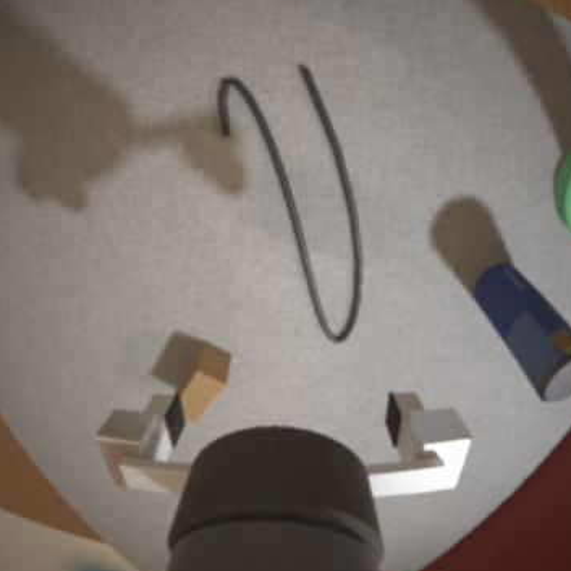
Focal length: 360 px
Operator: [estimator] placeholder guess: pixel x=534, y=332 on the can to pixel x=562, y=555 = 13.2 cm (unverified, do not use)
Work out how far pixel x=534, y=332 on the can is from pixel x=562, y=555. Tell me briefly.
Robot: Straight-line distance, pixel x=534, y=332 on the can to pixel x=562, y=555: 58 cm.
